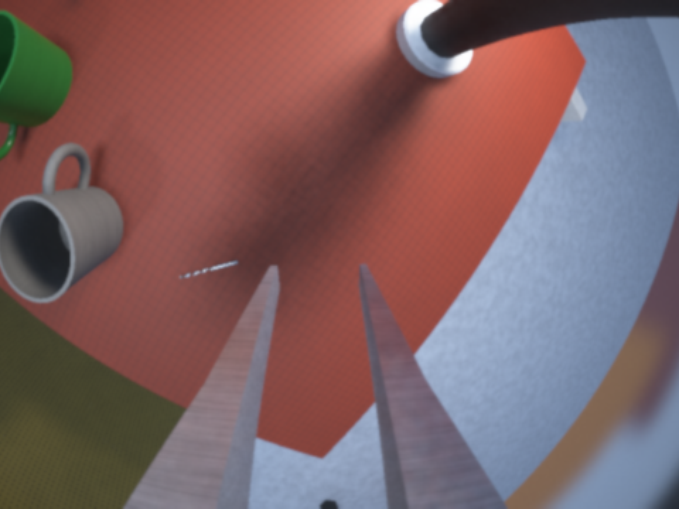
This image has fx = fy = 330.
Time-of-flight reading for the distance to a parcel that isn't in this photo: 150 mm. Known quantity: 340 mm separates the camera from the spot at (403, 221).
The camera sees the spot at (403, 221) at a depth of 340 mm.
